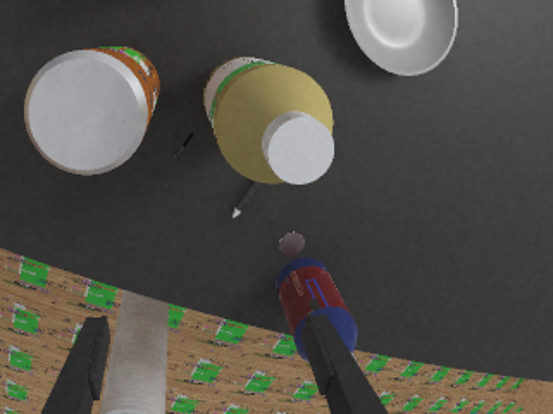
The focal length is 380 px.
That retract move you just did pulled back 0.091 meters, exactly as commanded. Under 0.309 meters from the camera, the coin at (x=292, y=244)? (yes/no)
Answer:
No.
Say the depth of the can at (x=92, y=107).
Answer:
About 0.167 meters.
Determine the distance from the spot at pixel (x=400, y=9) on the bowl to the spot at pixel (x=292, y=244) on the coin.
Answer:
About 0.238 meters.
